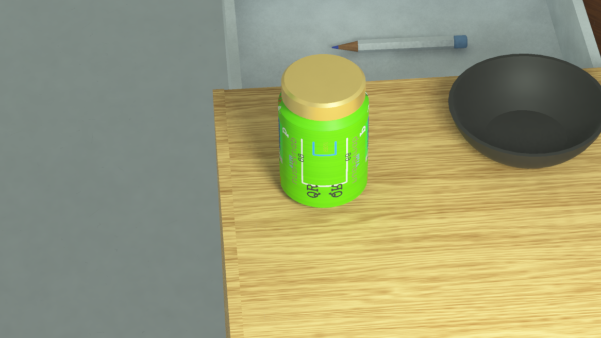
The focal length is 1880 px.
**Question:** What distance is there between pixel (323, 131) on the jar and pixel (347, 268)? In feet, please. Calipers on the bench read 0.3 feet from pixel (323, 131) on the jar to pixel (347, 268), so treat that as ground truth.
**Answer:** 0.3 feet

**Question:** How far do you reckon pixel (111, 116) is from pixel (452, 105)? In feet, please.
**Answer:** About 6.8 feet

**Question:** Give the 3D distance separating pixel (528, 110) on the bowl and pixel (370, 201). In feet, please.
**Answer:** About 0.5 feet

